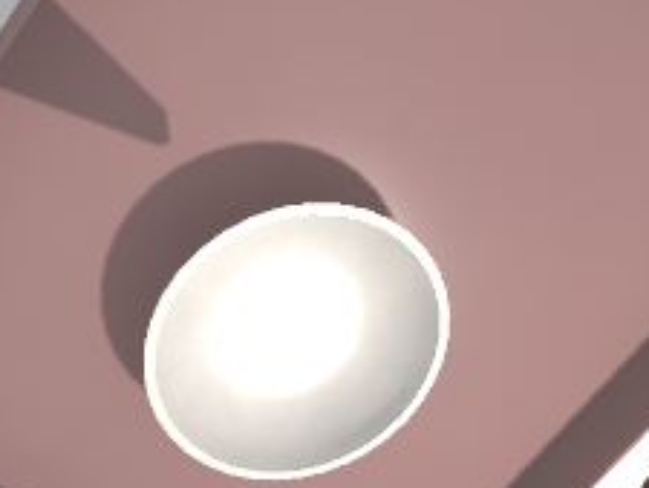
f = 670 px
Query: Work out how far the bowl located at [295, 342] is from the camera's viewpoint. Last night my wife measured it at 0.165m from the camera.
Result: 0.165m
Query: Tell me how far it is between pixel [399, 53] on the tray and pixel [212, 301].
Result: 0.07m
